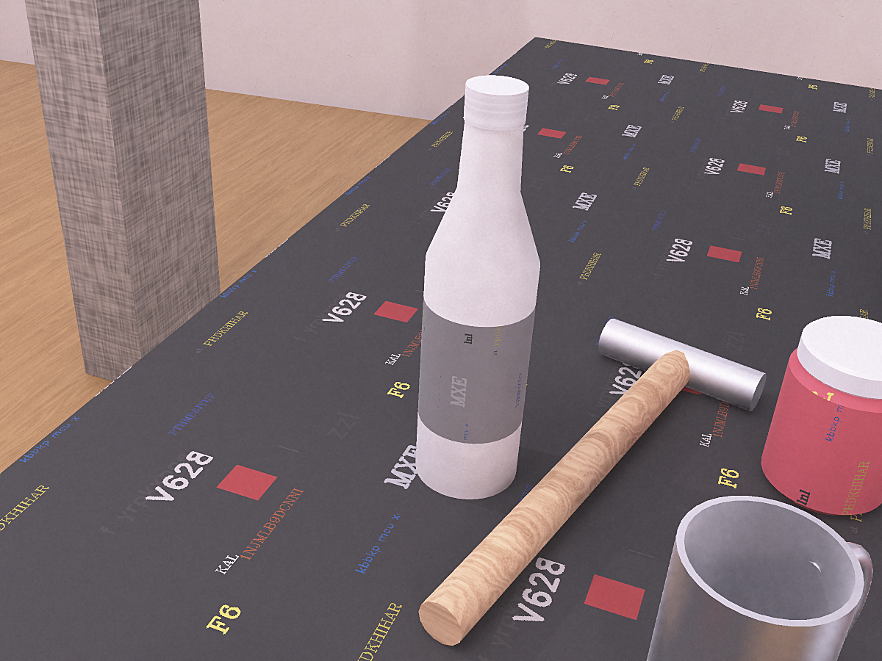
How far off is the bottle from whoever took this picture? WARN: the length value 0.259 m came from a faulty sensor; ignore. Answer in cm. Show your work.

Physical span ≈ 23.4 cm
Edge pixels: (463, 498), (498, 75)
Apparent span = √((498 − 463)² + (498 − 75)²) = 424 px
Focal length ≈ 990 px
Depth = focal length × physical span ÷ apparent span = 990 × 23.4 ÷ 424 = 54.6 cm
